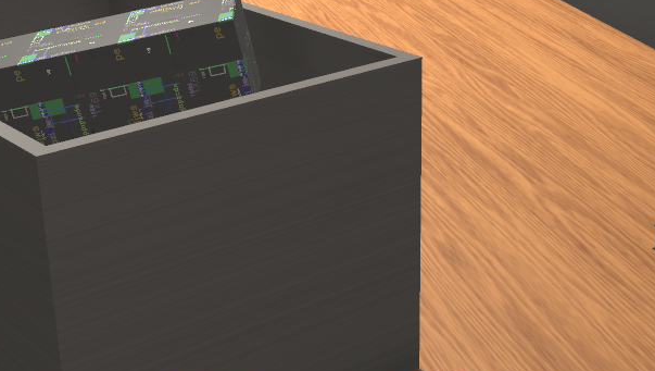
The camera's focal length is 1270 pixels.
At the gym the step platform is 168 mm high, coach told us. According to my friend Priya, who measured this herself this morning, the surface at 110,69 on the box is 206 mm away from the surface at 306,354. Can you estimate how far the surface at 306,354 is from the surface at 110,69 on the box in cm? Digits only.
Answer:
20.6
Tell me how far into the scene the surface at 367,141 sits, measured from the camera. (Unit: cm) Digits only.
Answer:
73.9
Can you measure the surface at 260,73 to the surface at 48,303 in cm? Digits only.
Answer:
28.2
